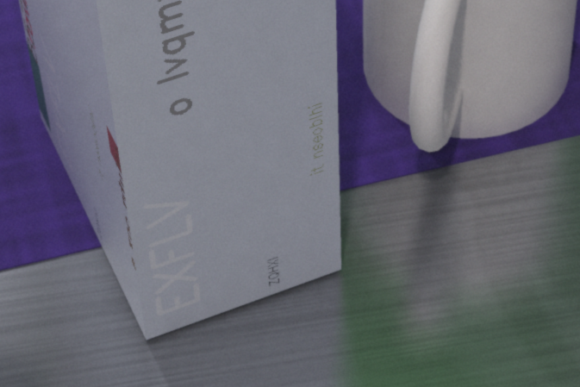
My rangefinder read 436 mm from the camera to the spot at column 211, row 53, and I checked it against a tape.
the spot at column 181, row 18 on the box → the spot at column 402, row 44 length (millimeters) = 117
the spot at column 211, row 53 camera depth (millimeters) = 436
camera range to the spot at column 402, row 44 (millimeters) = 527
